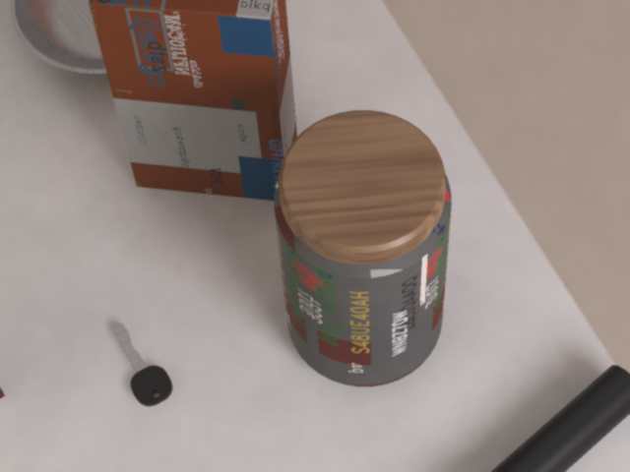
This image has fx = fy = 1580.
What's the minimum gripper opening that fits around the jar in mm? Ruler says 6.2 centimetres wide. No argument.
That's given as 62 millimetres.
